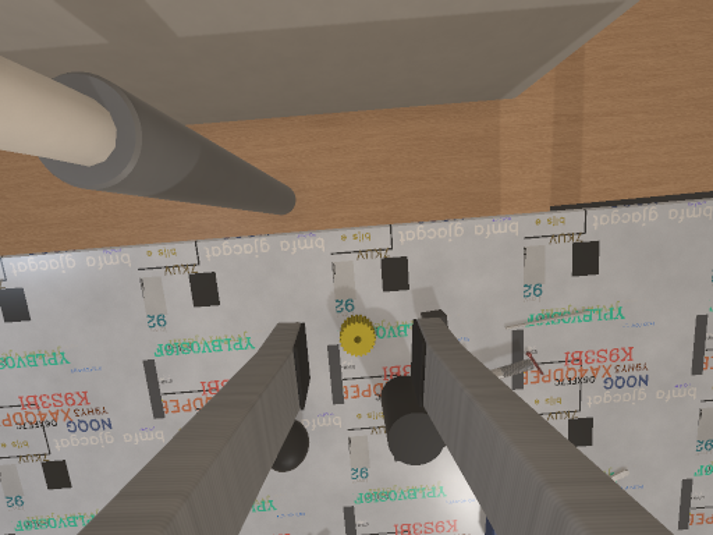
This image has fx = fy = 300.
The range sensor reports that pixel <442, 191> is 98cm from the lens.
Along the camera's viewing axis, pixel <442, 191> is 98cm out.
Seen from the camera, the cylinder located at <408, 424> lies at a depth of 25.8cm.
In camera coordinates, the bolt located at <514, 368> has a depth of 30.3cm.
